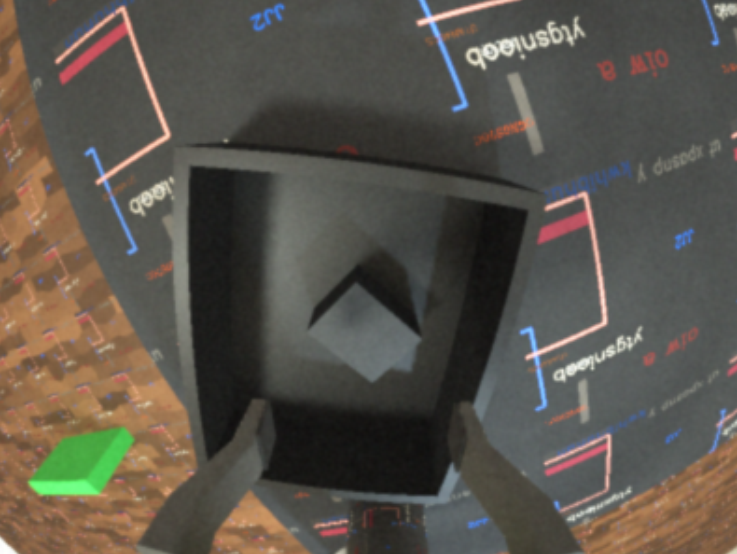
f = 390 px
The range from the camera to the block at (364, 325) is 0.21 m.
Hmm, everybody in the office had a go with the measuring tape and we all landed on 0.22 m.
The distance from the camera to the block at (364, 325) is 0.22 m.
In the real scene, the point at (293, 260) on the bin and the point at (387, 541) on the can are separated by 0.23 m, point to point.
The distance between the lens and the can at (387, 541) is 0.25 m.
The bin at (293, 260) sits 0.24 m from the camera.
